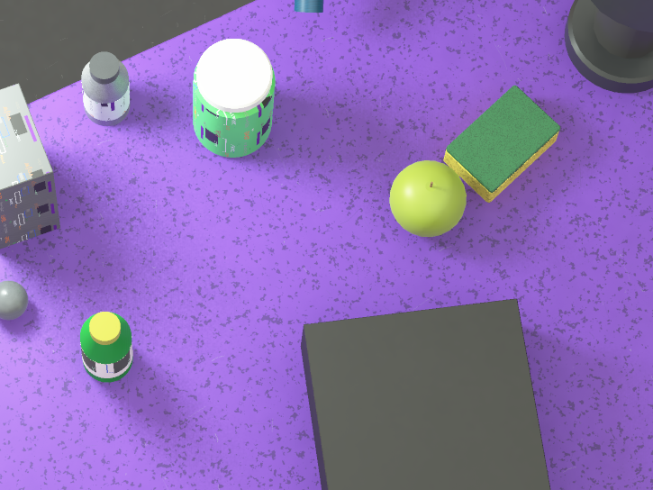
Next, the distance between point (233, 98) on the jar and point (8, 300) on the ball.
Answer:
30 centimeters
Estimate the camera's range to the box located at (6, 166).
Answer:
261 centimeters
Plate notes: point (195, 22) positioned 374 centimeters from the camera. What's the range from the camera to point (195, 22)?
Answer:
374 centimeters
